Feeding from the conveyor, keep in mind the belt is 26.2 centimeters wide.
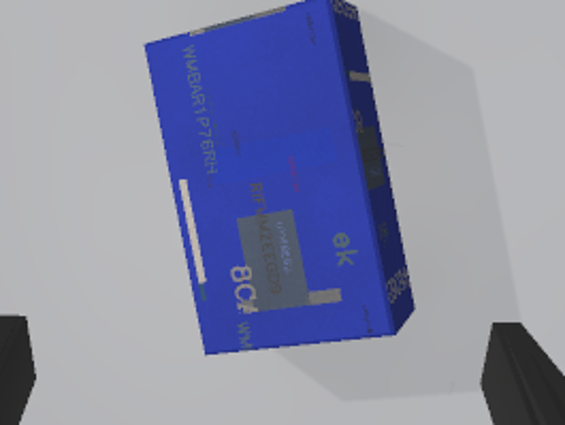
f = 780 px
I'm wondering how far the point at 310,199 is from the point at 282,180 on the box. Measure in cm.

0.7 centimeters

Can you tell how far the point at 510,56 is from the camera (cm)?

16.6 centimeters

